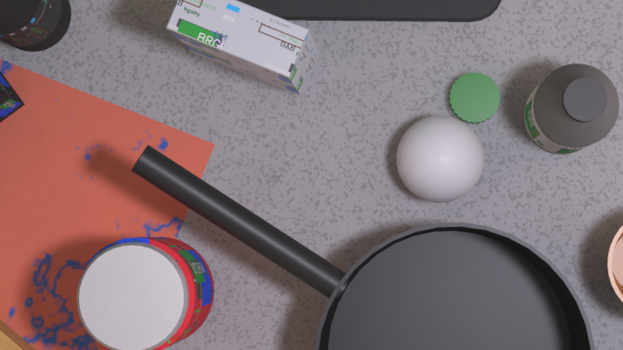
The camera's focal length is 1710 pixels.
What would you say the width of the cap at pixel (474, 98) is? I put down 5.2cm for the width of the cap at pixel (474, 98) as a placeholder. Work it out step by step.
Distance ≈ 132.4 cm
Endpoints: (456, 80), (492, 115)
Span in the image = √((492 − 456)² + (115 − 80)²) = 50 px
True span = distance × span in the image / focal length = 132.4 × 50 / 1710 = 3.9 cm
